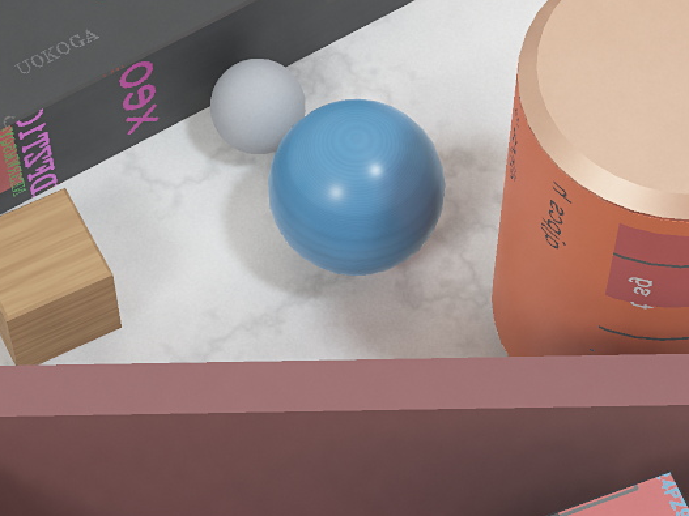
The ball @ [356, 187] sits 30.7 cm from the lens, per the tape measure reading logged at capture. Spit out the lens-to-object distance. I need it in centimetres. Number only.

30.7

